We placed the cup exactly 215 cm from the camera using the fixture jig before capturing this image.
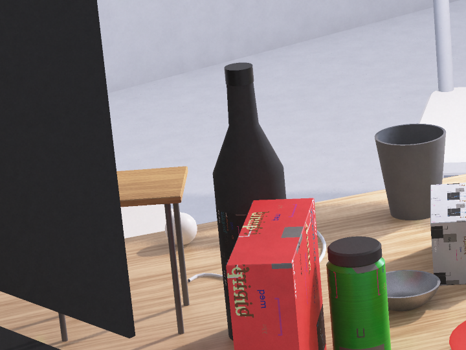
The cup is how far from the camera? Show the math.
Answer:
Depth = 215.0 cm (from the question)
So the depth is 215.0 cm.
